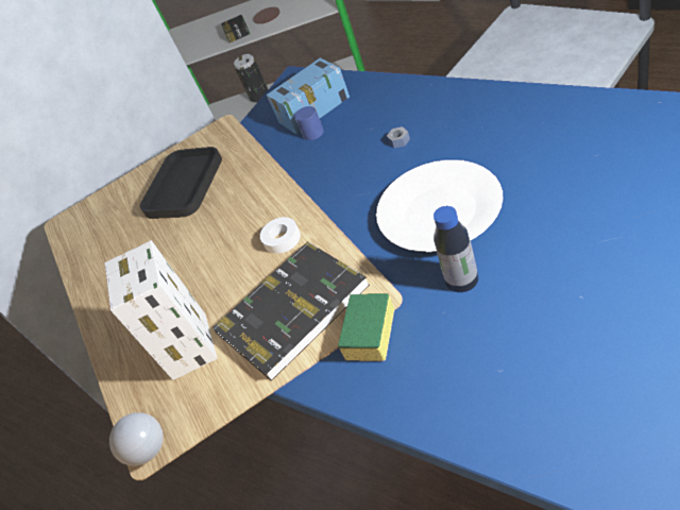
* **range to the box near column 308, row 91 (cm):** 125
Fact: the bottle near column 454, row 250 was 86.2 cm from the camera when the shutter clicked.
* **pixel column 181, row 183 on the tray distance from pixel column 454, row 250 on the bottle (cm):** 62.4
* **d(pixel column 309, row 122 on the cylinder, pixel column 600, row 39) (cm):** 100.2
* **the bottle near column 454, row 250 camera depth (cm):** 86.2
